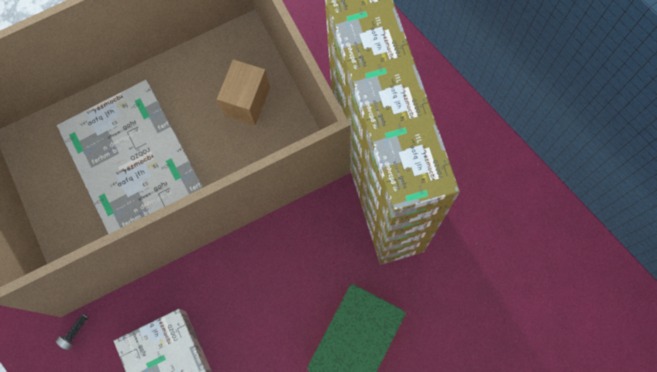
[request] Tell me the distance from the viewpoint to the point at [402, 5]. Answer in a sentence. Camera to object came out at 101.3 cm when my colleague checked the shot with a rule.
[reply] It's 101.3 cm.
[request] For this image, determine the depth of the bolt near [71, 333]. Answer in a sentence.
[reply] The depth is 77.6 cm.
